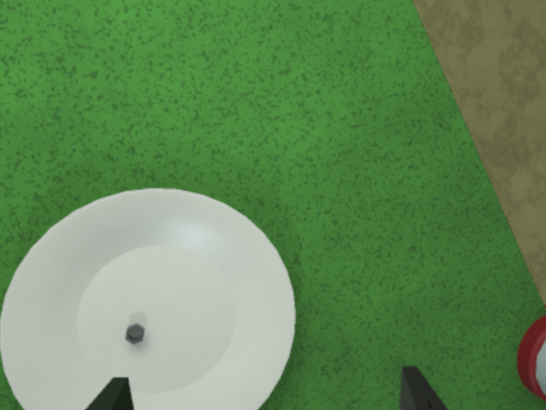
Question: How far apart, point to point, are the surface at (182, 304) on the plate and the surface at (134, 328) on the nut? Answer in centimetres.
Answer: 3.9

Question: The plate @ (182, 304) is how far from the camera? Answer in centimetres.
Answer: 38.2

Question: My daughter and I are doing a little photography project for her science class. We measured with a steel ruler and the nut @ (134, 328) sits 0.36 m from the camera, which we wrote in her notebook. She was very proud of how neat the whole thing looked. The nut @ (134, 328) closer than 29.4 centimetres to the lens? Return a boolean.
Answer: False

